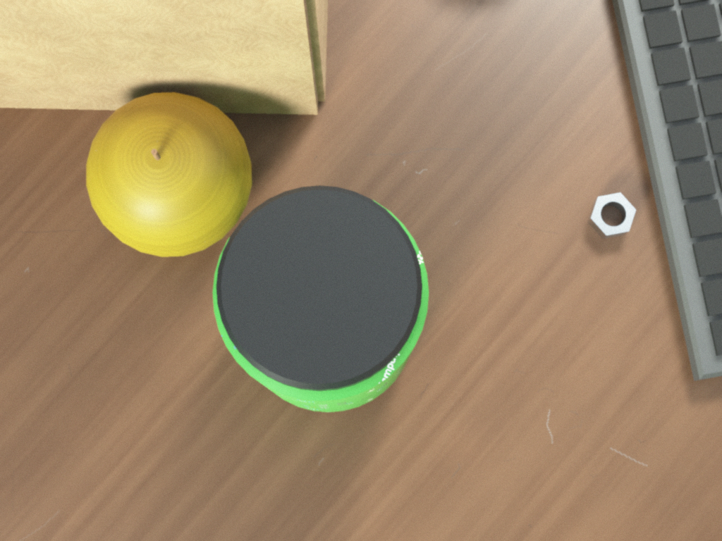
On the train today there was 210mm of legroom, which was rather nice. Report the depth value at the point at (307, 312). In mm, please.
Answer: 462
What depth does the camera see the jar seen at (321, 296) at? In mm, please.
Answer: 463
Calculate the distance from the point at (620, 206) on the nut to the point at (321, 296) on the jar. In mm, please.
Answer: 209
